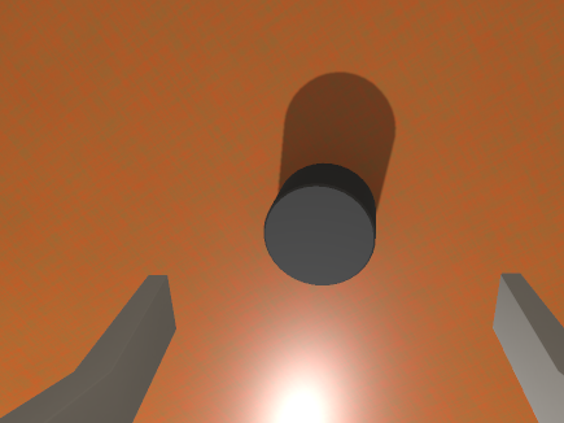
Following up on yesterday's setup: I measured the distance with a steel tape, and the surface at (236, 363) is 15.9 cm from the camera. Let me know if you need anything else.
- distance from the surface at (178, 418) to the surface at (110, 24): 13 cm.
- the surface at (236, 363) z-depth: 15.9 cm.
